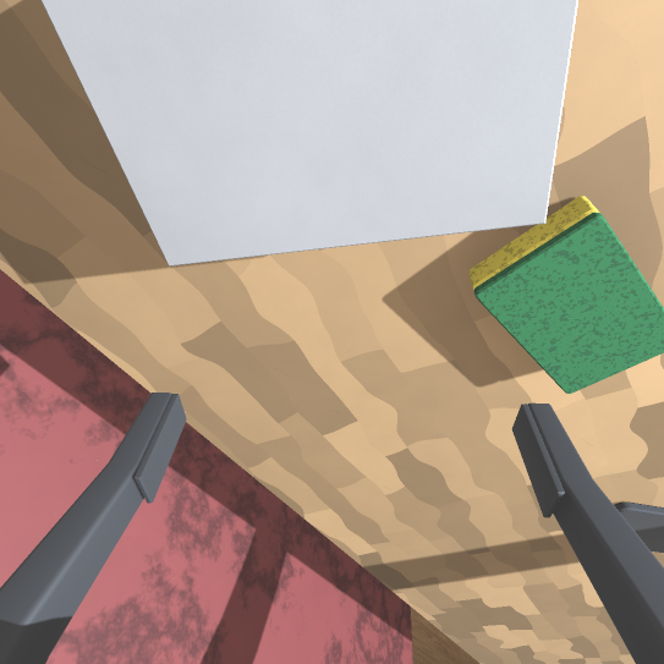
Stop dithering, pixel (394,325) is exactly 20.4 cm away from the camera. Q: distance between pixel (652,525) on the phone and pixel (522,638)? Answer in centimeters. It comes to 27.9 centimeters.
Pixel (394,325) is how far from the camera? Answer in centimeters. 20.4 centimeters, going by the figure you gave.
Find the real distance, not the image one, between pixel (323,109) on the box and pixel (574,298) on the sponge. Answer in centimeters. Straight line: 12 centimeters.
